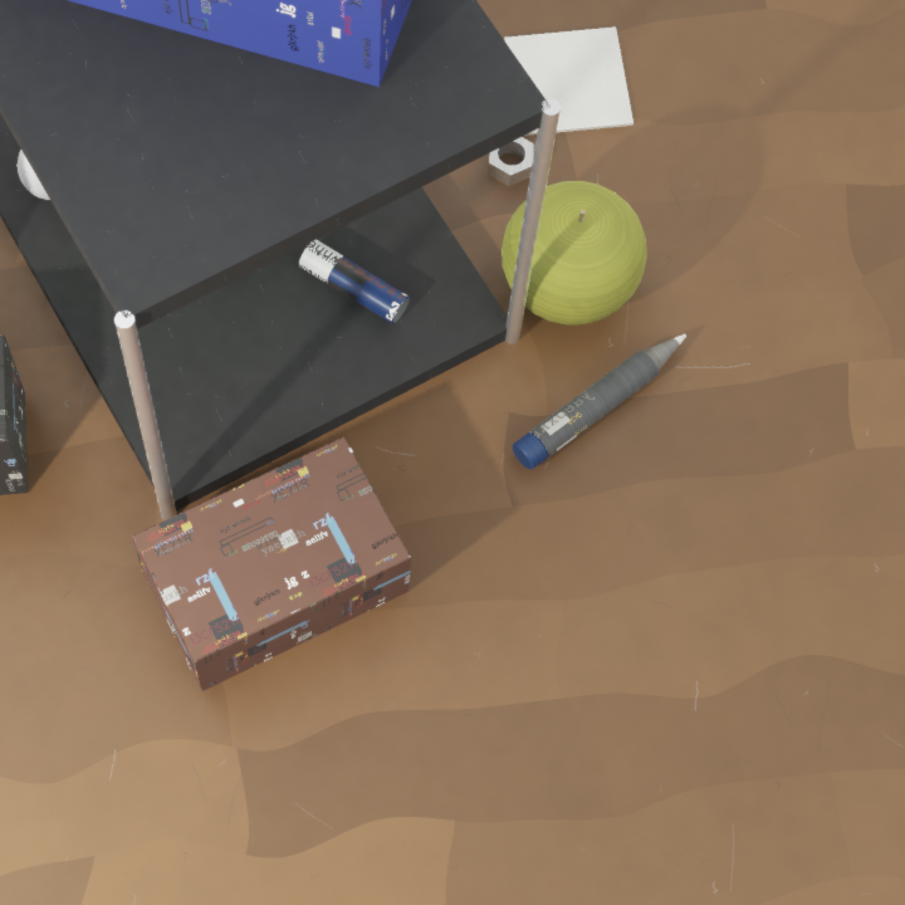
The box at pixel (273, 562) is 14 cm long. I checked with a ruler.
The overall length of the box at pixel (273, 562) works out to 14 cm.
